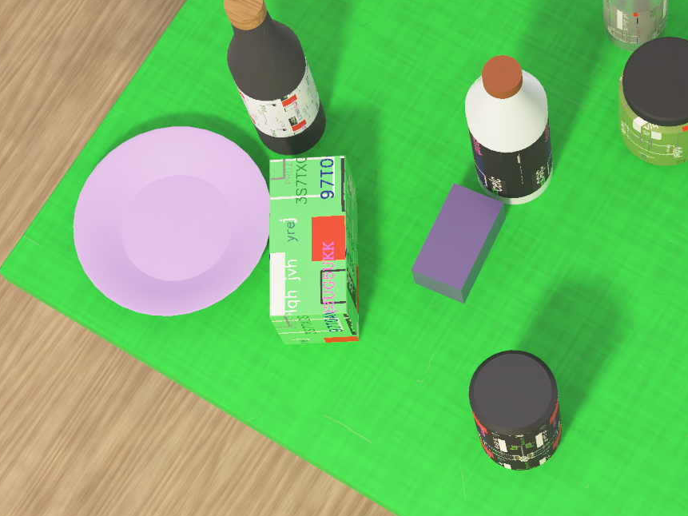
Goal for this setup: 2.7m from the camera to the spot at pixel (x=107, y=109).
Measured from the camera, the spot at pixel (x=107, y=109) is 2.5m away.
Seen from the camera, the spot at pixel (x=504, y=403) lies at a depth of 1.47m.
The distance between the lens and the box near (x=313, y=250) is 1.57m.
